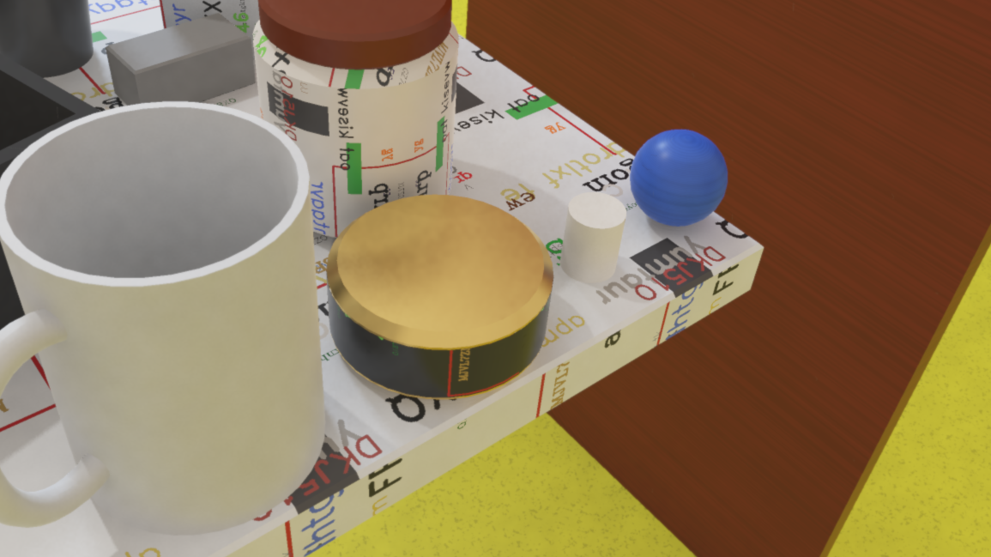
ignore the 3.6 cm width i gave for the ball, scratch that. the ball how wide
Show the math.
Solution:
Depth ≈ 43.5 cm
Endpoints: (630, 178), (727, 178)
Apparent size = 727 − 630 = 97 px
Focal length ≈ 1010 px
Actual size = depth × apparent size / focal length = 43.5 × 97 / 1010 = 4.2 cm
